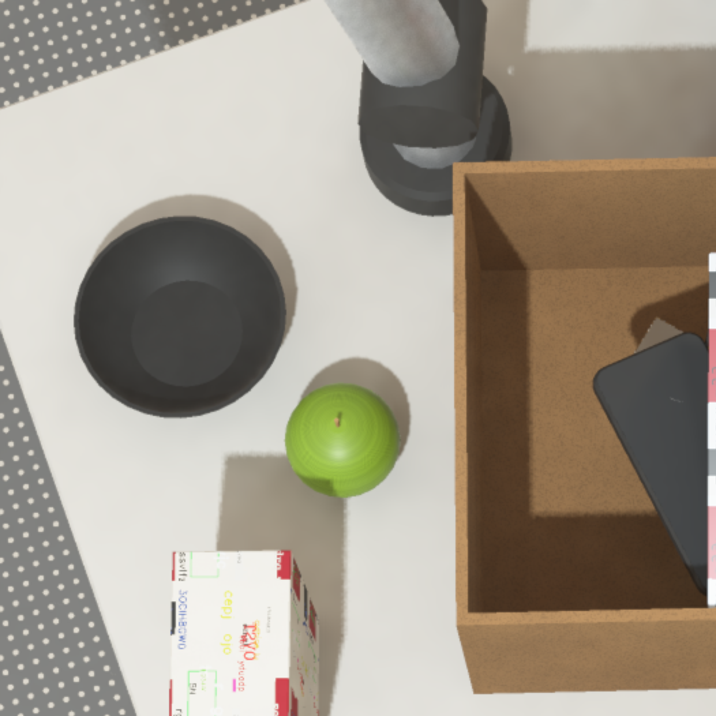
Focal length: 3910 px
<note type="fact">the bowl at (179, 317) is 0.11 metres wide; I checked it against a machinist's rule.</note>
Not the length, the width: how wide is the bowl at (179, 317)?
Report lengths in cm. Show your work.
Physical size: about 11.0 cm (from the question)
No estimate is needed, so the answer is 11.0 cm.
